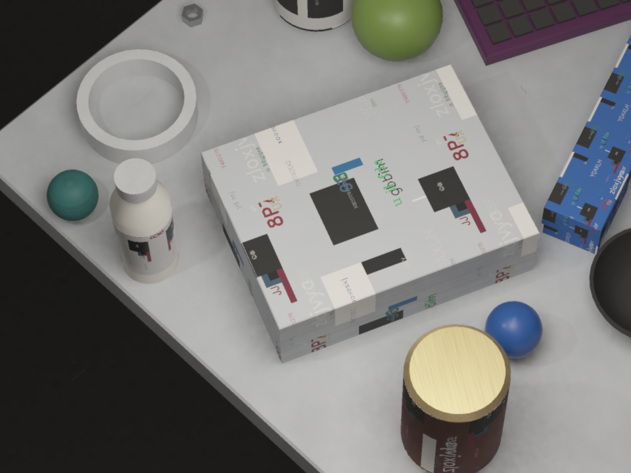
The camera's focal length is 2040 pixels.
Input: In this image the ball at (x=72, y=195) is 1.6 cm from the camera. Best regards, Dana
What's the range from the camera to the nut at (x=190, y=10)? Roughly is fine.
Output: 1.7 metres
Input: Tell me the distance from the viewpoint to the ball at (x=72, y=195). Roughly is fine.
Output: Roughly 1.6 metres. The 1.6 cm figure must have the wrong number or unit.
